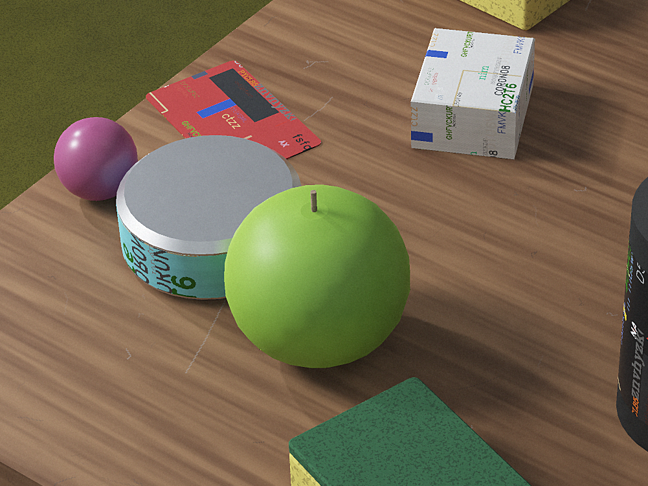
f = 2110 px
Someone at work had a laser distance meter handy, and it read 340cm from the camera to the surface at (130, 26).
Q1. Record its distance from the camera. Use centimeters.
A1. 340cm

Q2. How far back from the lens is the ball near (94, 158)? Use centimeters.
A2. Approximately 136cm

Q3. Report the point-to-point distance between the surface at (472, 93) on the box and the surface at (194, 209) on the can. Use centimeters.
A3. Approximately 22cm

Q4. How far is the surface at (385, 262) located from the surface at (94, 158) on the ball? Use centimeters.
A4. Approximately 24cm

